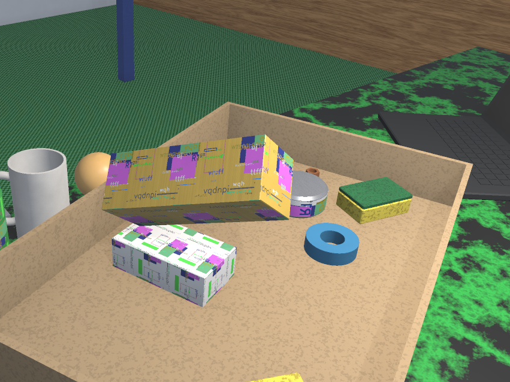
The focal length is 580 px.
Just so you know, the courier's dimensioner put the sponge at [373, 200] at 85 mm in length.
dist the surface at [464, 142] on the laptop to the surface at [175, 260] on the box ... 560 mm
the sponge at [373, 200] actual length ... 85 mm
